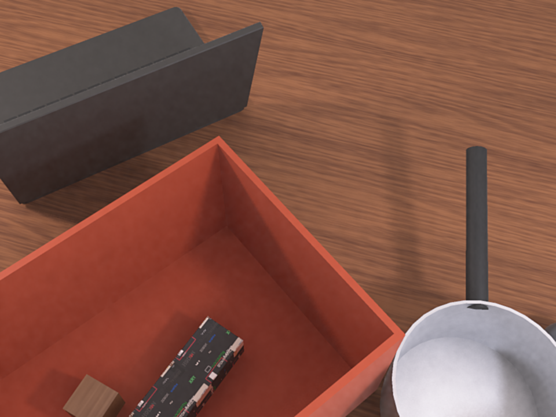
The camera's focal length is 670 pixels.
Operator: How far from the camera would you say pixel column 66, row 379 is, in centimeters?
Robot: 69.7 cm.
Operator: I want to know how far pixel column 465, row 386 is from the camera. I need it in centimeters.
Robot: 69.8 cm.
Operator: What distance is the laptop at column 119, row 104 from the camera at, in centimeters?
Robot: 69.2 cm.
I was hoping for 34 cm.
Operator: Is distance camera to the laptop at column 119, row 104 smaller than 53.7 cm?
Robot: Nope.
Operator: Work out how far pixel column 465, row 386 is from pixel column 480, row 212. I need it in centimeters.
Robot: 18.4 cm.
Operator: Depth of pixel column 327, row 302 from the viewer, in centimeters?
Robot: 64.7 cm.
